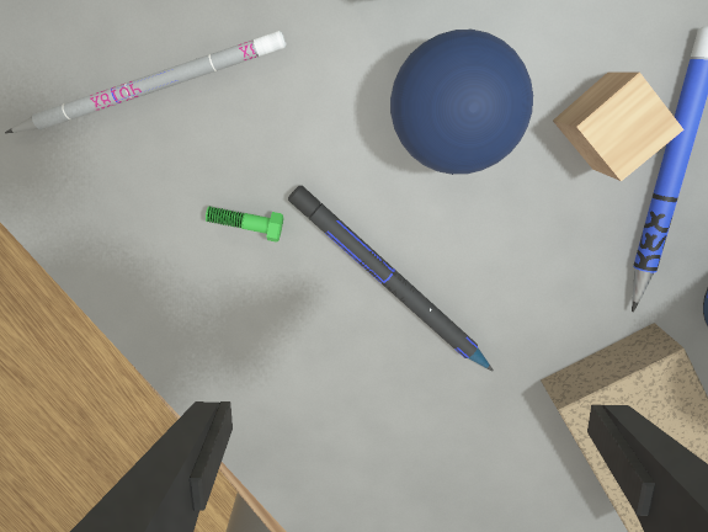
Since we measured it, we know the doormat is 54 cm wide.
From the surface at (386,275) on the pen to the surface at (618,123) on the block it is 11.9 cm.
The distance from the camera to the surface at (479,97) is 20.5 cm.
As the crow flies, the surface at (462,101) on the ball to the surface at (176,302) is 17.4 cm.
